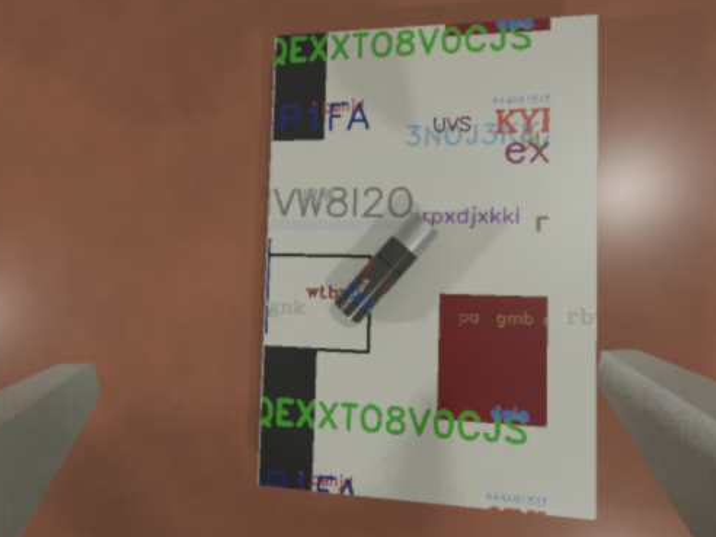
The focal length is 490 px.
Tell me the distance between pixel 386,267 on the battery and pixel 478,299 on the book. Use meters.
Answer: approx. 0.041 m
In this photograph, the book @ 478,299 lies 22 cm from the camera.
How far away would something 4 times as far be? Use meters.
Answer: 0.88 m
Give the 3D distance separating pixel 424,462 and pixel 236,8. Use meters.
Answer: approx. 0.258 m
